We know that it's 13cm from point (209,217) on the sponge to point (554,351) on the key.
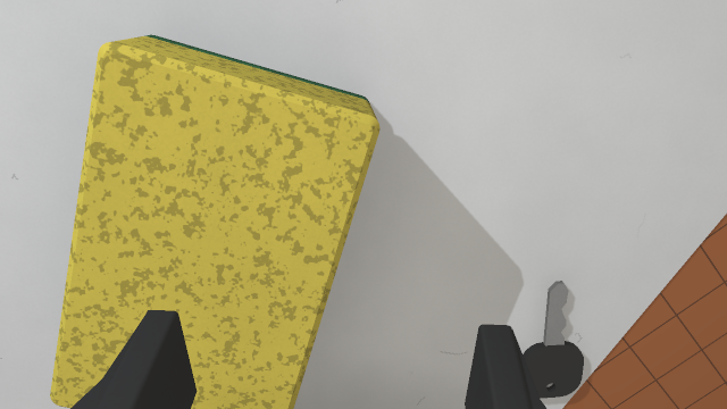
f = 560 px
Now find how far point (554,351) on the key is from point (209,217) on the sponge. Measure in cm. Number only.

13

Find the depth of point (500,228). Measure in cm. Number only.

18.2

